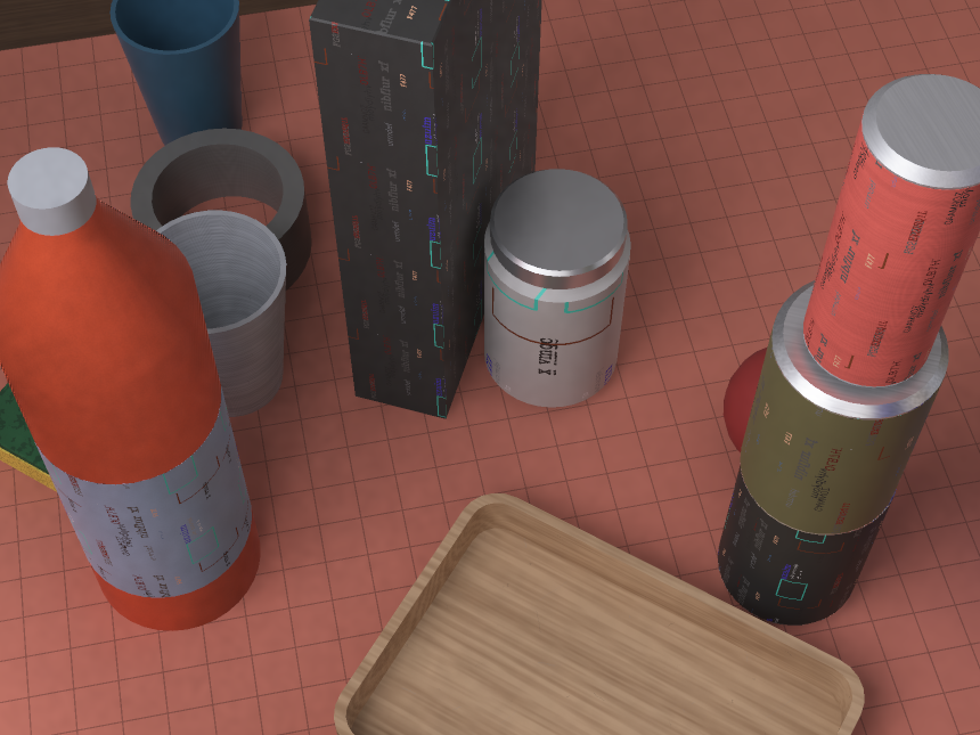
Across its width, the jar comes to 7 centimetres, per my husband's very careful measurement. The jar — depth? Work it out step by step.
Real size = 7.0 cm, as given
Opposite edges: (484, 288), (625, 288)
Apparent size = 625 − 484 = 141 px
Focal length ≈ 1650 px
Depth = focal length × real size ÷ apparent size = 1650 × 7.0 ÷ 141 = 81.9 cm
